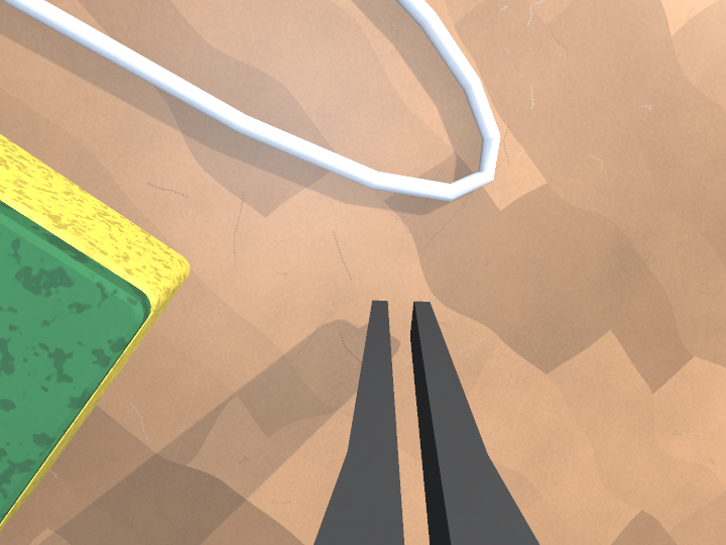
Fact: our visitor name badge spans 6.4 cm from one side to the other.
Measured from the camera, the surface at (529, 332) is 12.9 cm away.
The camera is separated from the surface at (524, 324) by 12.8 cm.
